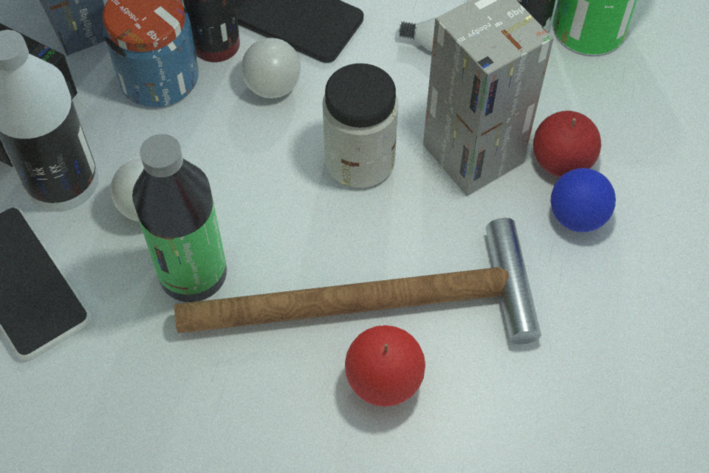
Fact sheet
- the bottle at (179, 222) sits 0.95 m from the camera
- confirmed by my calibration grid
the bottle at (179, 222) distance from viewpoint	0.95 m
